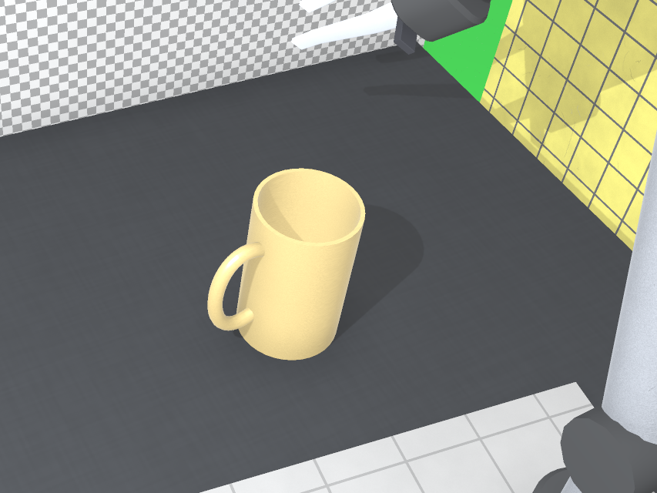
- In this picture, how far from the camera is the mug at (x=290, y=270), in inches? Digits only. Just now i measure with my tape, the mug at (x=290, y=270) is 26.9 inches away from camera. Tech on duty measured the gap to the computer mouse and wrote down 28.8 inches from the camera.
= 26.9
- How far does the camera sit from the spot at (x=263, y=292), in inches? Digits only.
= 27.9
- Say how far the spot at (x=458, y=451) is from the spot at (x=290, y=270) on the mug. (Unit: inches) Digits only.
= 6.6
